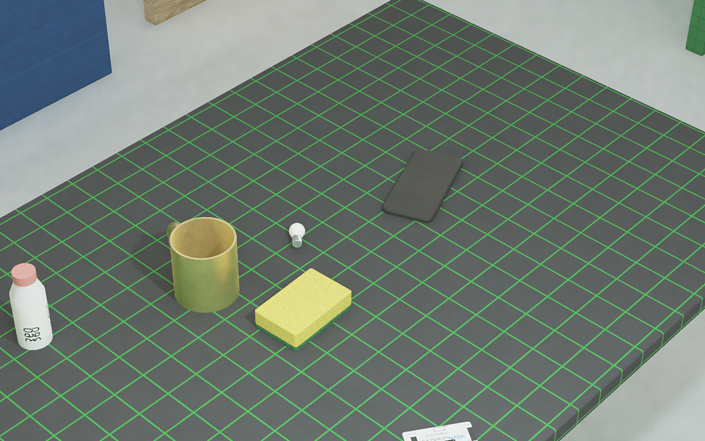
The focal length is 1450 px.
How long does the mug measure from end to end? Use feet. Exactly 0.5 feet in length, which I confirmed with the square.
0.5 feet end to end.
